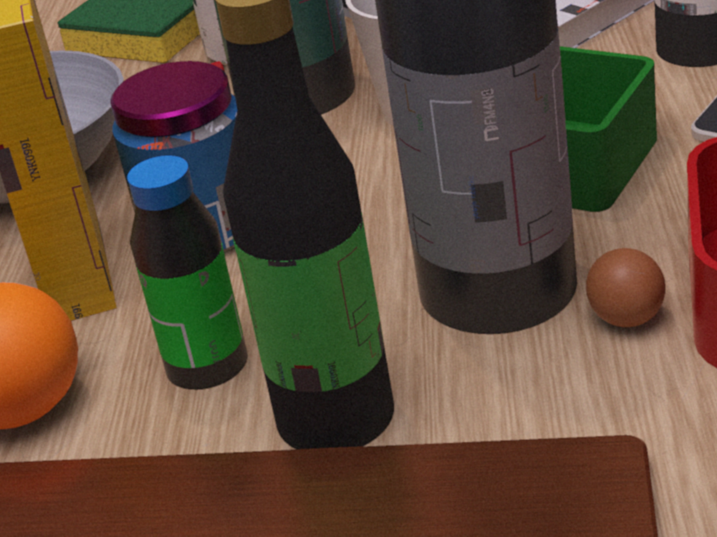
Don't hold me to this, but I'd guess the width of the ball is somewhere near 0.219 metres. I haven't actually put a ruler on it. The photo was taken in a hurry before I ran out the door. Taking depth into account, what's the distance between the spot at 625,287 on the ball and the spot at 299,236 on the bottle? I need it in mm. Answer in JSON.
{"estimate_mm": 186}
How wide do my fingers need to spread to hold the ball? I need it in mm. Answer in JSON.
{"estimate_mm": 40}
